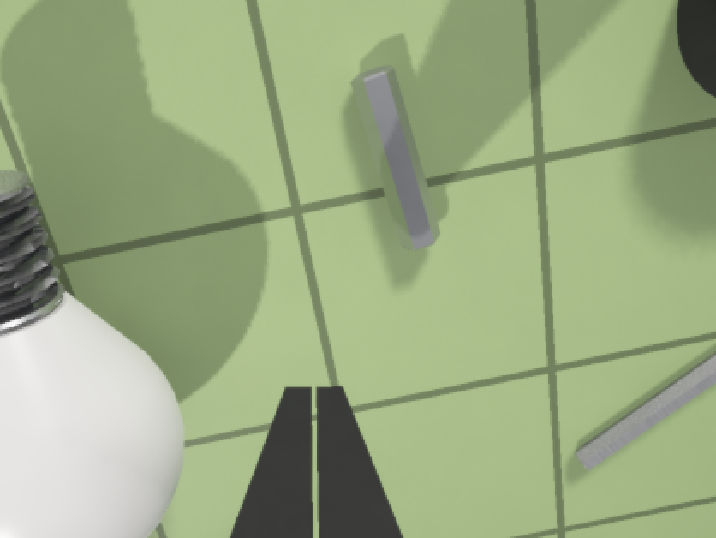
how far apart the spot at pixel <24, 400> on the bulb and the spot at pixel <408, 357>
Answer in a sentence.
It comes to 0.097 m.
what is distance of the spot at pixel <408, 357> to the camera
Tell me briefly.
Estimated at 0.19 m.
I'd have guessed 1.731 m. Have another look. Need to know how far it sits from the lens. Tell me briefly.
Roughly 0.19 m.
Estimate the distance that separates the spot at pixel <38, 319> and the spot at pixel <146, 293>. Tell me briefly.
Looks like 0.041 m.
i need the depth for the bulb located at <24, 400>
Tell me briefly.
Depth: 0.128 m.
